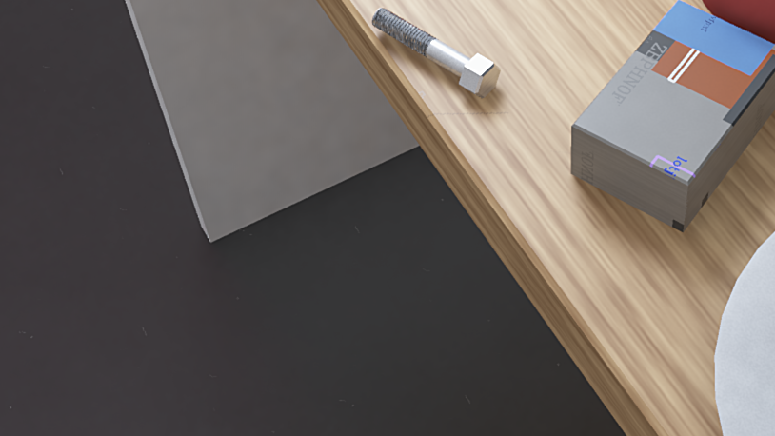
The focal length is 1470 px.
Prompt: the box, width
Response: 2 inches.

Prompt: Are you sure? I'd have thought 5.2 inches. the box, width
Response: 2 inches.

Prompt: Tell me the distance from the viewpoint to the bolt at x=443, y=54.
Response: 20.4 inches.

